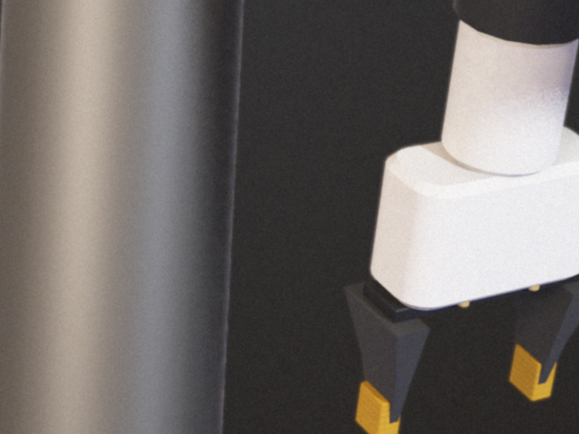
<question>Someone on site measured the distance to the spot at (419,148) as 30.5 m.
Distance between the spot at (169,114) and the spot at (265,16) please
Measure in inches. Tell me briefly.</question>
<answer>I get 143.1 in.</answer>
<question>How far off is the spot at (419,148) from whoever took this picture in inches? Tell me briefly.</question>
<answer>30.5 m can't be right. It looks like about 30.5 in.</answer>
